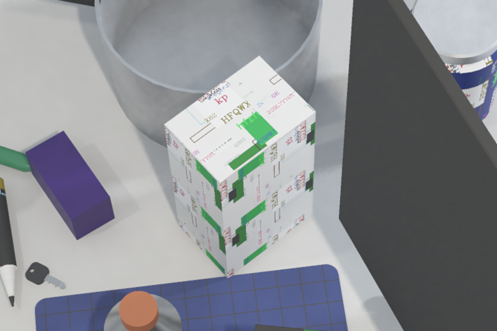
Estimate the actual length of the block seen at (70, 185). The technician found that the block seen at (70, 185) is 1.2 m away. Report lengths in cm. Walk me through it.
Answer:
Distance ≈ 120.0 cm (given)
Opposite edges: (41, 142), (99, 227)
Apparent size = √((99 - 41)² + (227 - 142)²) = 103 px
Focal length ≈ 1510 px
True size = distance · apparent size / focal length = 120.0 · 103 / 1510 = 8.2 cm
